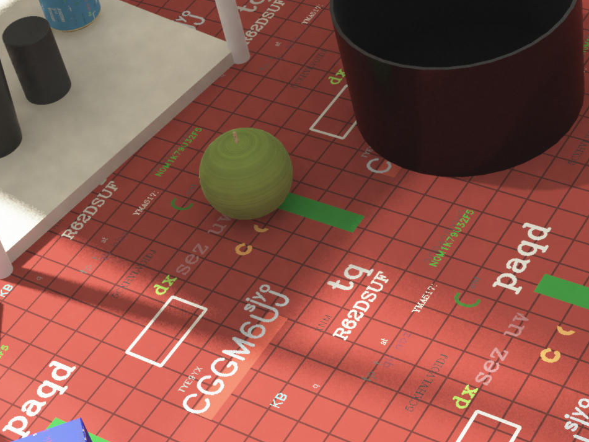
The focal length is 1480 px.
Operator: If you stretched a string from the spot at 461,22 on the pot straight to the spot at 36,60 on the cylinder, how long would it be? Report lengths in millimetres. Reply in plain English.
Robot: Somewhere around 375mm.
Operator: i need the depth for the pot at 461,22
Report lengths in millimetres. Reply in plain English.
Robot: Looks like 1308mm.
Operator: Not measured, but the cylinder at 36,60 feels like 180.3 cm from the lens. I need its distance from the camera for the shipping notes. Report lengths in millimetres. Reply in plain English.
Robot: The cylinder at 36,60 sits about 1288mm away.
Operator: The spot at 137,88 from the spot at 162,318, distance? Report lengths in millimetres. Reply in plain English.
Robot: 267mm or so.
